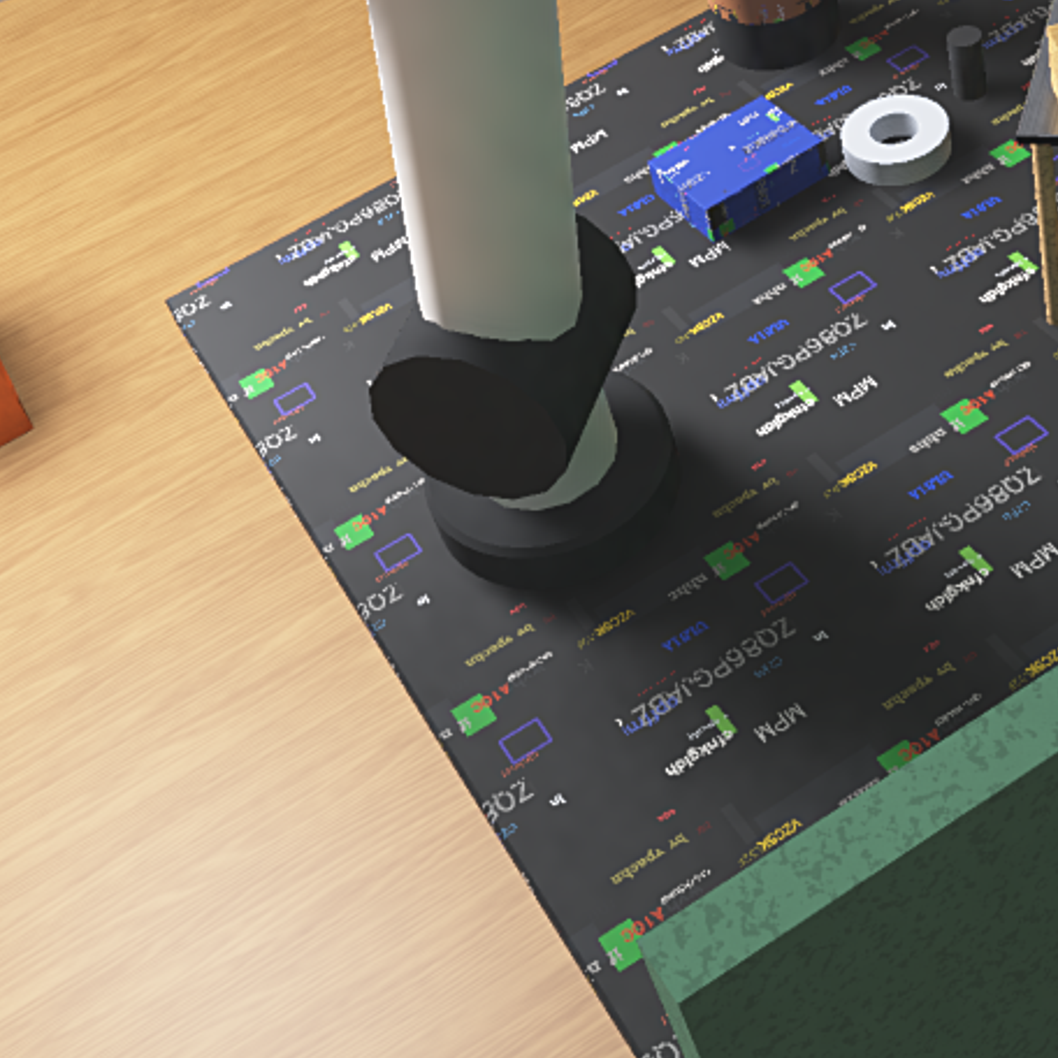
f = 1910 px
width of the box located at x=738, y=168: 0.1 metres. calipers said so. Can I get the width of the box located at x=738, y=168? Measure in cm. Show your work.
Real size = 10.0 cm (as stated)
So the width is 10.0 cm.
